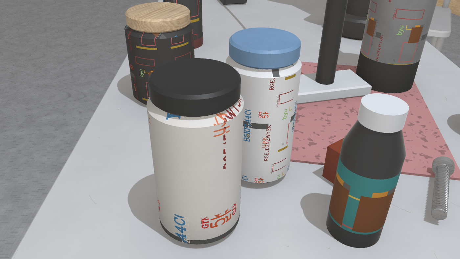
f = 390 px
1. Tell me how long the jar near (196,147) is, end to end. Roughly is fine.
Approx. 14 cm
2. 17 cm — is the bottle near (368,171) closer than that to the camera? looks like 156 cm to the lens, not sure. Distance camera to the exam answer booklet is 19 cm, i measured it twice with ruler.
No
